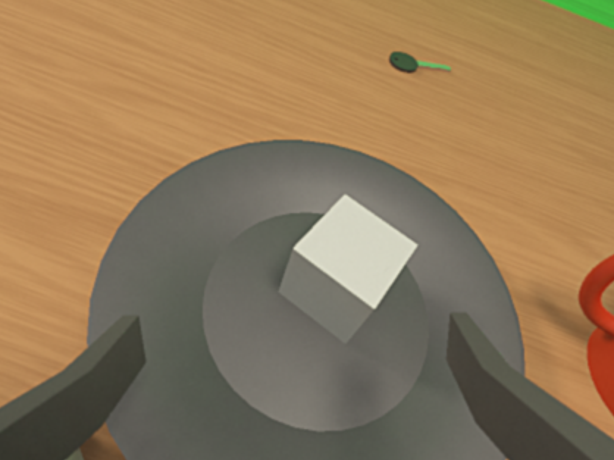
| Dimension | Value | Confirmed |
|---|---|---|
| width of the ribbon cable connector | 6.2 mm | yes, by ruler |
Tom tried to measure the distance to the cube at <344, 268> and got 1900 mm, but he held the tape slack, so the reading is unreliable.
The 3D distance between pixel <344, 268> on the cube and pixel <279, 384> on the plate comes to 57 mm.
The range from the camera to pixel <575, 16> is 500 mm.
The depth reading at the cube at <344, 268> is 166 mm.
